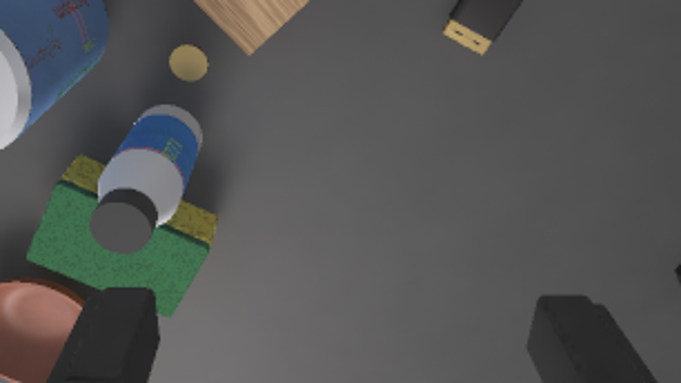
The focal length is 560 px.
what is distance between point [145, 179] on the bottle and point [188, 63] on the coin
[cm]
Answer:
8.7 cm.
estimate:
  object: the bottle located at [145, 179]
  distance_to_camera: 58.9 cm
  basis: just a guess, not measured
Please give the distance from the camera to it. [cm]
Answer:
27.8 cm.
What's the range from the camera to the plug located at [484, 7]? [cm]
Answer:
31.2 cm.
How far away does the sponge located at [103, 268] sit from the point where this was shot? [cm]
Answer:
35.9 cm.
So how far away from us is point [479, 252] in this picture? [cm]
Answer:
41.4 cm.
